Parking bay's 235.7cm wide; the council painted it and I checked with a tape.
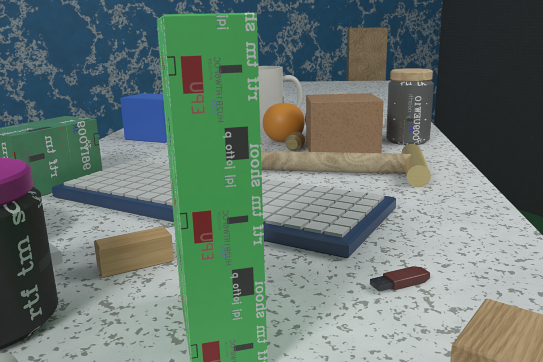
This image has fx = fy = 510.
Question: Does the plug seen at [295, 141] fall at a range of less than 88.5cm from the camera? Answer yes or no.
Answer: yes

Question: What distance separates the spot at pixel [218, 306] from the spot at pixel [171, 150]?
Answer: 8.5cm

